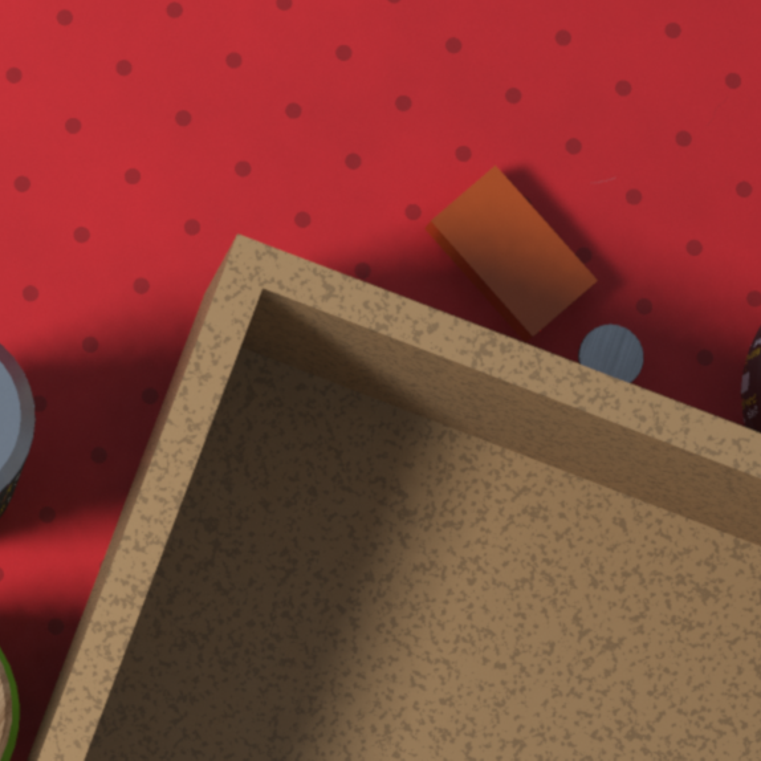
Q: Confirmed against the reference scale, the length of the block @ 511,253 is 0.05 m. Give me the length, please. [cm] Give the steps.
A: Real span ≈ 5.0 cm (from the question)
Answer: 5.0 cm
